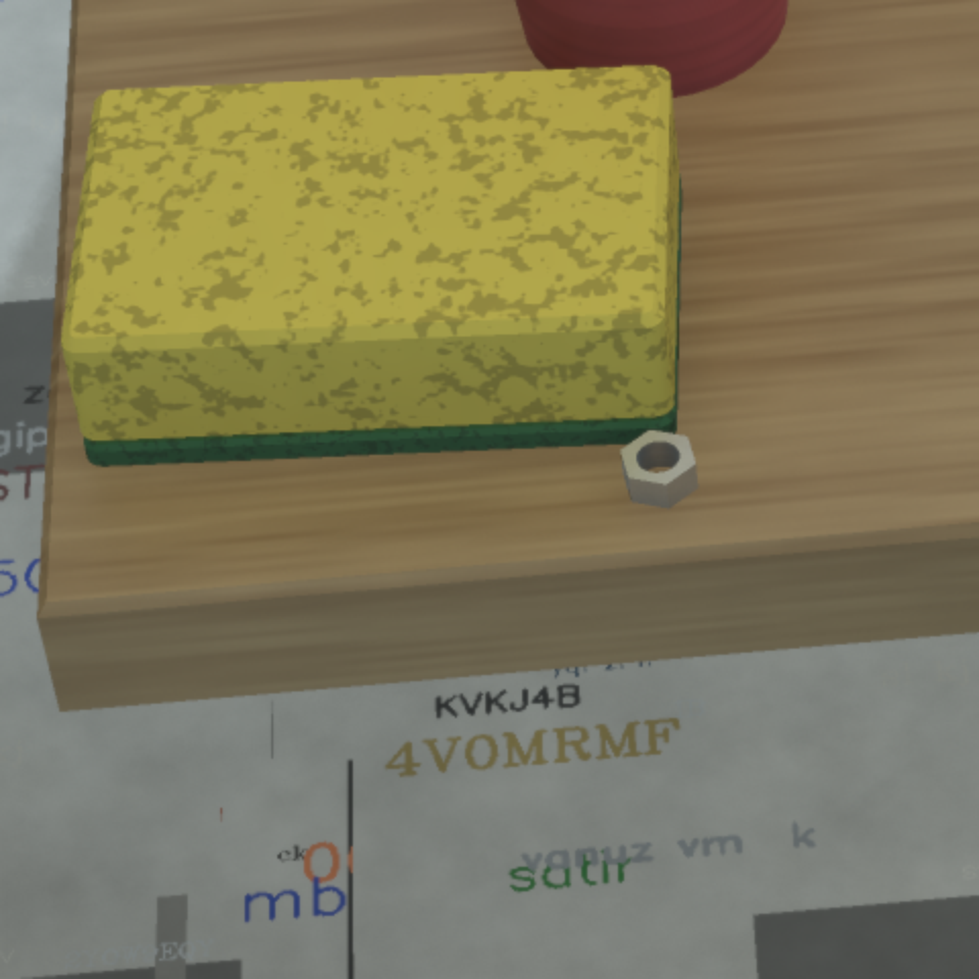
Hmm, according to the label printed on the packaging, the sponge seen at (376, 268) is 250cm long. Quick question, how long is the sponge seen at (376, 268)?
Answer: About 11.4cm, going by the photo. Is 250cm a typo?
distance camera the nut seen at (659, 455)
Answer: The nut seen at (659, 455) sits about 96.7cm away.
